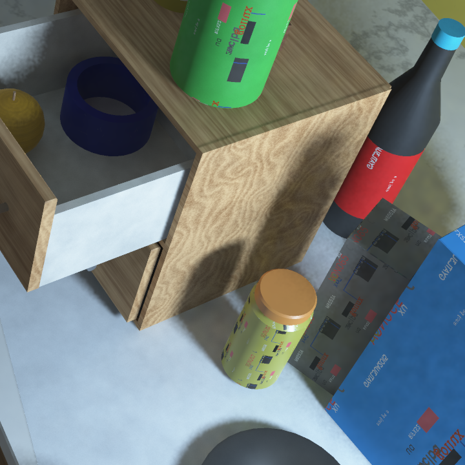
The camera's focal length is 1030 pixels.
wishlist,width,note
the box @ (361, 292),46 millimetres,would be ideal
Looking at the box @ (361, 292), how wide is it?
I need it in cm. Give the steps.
Depth ~ 98.8 cm
Endpoints: (327, 275), (386, 315)
Span in pixels = sqrt((386 - 327)**2 + (315 - 275)**2) = 71 px
Real span = depth * span in pixels / focal length = 98.8 * 71 / 1030 = 6.8 cm
